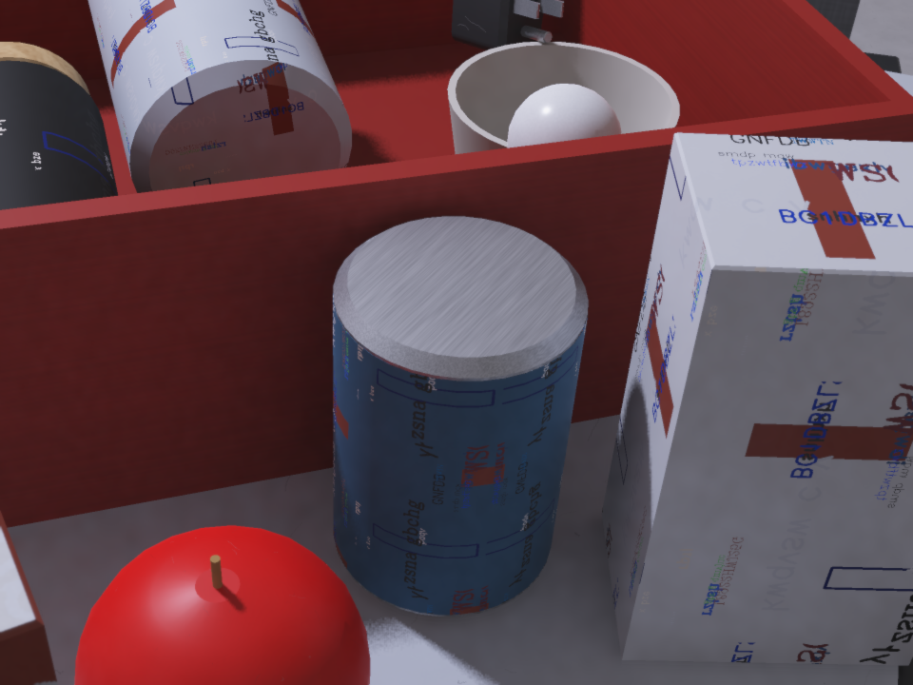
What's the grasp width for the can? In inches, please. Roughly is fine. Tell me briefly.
Close to 3 in.
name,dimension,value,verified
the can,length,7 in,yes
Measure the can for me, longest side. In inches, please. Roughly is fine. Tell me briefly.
7 in.
